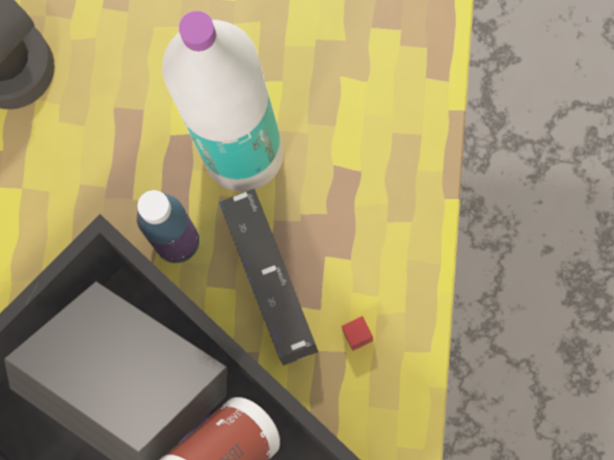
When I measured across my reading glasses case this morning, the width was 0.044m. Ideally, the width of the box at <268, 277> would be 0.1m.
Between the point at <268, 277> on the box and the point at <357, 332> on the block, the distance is 0.11m.
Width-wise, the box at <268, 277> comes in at 0.04m.
